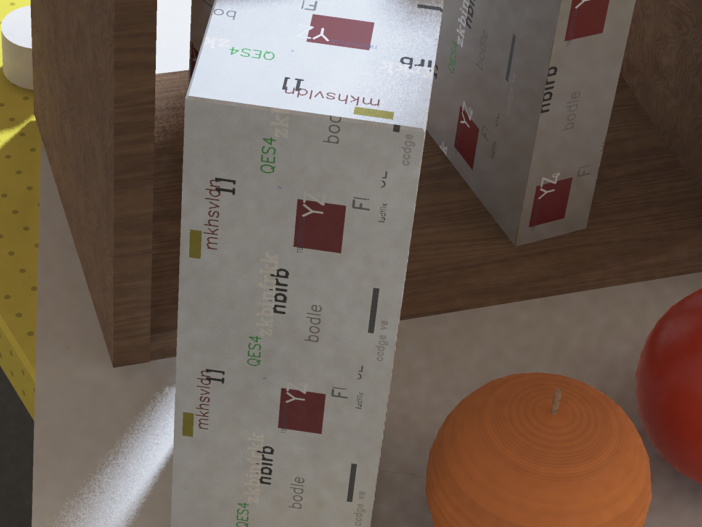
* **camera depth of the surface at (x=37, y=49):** 83 cm
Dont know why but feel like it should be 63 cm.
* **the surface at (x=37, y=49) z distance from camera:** 83 cm
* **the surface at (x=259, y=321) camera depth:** 62 cm
